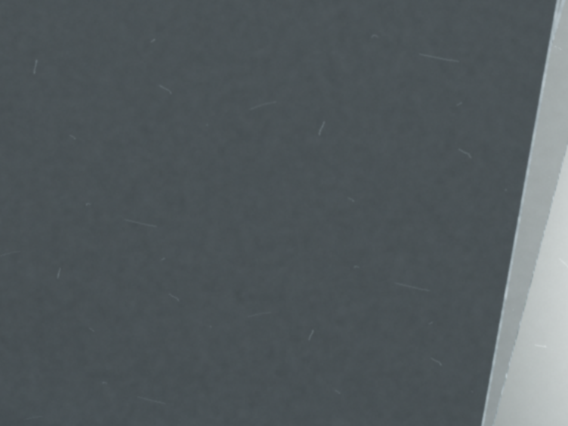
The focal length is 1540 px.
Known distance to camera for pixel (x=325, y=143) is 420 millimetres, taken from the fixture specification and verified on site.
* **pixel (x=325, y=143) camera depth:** 420 millimetres.
